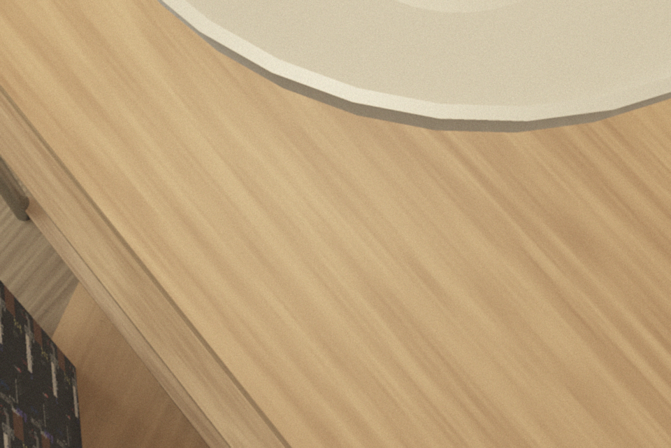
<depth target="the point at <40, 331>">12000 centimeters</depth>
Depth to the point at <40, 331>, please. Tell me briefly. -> About 72.3 centimeters, going by the photo. Is 12000 centimeters a typo?
